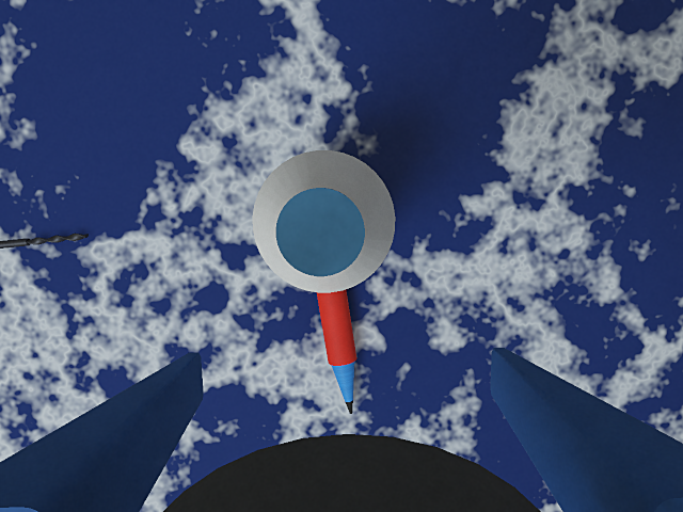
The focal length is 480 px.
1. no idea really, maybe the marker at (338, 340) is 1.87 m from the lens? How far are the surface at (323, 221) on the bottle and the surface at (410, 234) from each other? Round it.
0.15 m
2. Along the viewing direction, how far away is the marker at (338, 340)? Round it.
0.29 m
